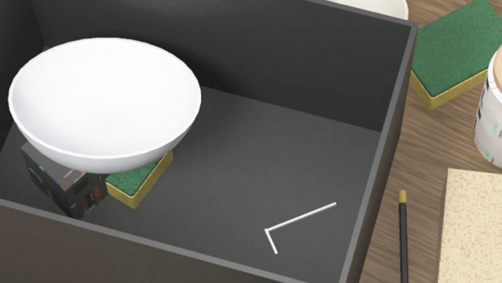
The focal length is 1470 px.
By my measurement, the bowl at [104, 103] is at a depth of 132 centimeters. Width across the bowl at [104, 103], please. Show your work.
Depth ≈ 132.0 cm (as stated)
Opposite edges: (10, 105), (198, 105)
Span in the image = 198 - 10 = 188 px
Physical span = depth × span in the image / focal length = 132.0 × 188 / 1470 = 16.9 cm
